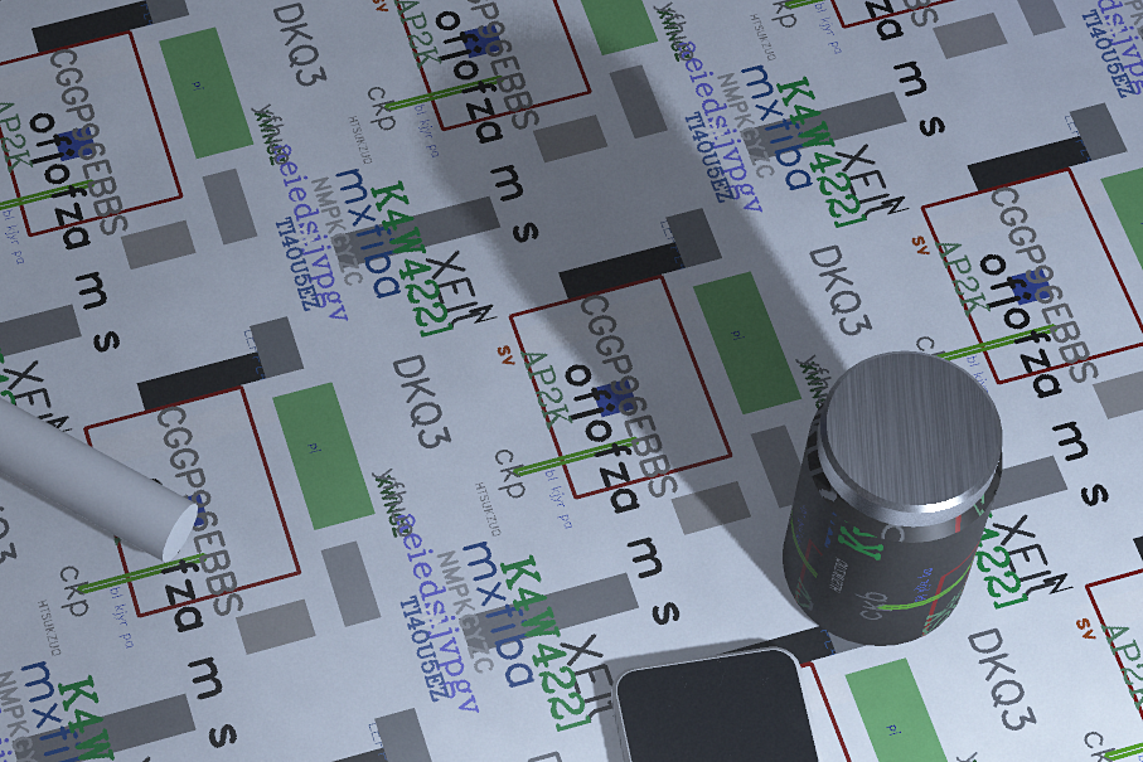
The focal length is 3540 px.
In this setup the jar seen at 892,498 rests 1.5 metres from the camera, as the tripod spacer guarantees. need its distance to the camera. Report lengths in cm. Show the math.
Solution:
Distance from the camera: about 150.0 cm (as stated)
There's nothing to calculate: the depth is 150.0 cm.
